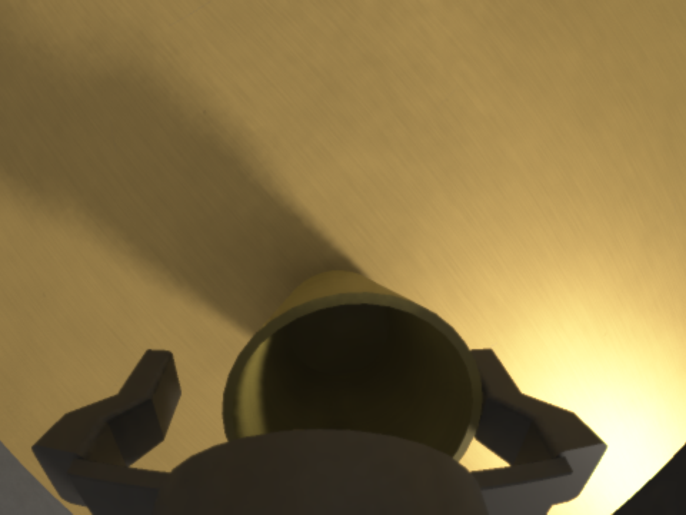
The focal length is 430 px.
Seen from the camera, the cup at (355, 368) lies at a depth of 7.9 in.
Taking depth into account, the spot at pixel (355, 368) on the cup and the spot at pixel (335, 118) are 4.5 in apart.
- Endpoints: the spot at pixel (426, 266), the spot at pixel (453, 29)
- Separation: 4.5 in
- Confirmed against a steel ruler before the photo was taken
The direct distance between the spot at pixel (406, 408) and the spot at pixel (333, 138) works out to 4.6 in.
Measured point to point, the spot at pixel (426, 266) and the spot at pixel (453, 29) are 4.5 in apart.
